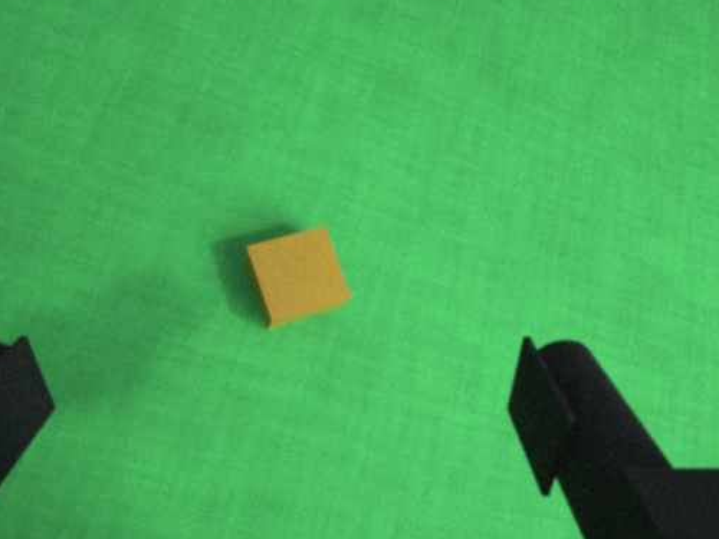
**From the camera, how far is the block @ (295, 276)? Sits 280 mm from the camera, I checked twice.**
280 mm

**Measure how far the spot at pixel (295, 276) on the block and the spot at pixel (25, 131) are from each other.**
183 mm

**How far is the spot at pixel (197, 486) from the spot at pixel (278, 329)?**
99 mm

